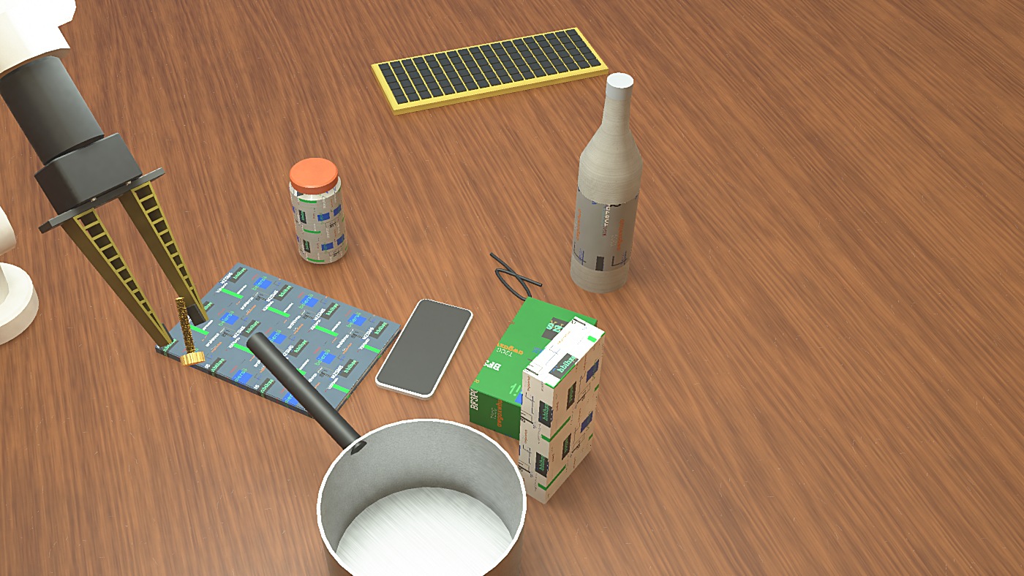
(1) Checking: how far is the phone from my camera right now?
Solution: 53 inches
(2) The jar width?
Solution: 2.4 inches
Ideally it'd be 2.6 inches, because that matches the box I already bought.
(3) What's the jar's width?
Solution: 2.4 inches
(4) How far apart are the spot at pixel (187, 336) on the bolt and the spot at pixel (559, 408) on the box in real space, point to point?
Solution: 14.7 inches
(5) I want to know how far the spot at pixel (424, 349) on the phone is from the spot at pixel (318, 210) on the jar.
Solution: 8.8 inches
